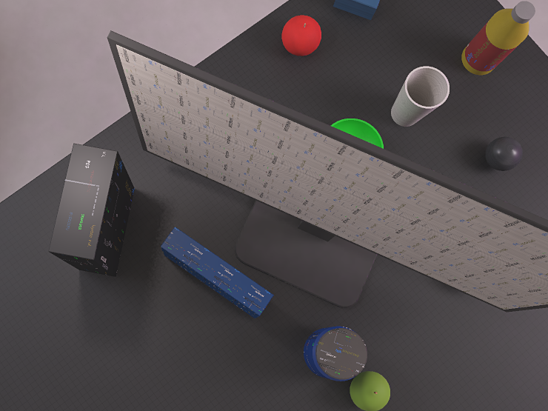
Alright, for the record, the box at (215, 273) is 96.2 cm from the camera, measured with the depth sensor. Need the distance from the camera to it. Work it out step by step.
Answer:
Distance from the camera ≈ 96.2 cm (your figure)
No estimate is needed, so the answer is 96.2 cm.
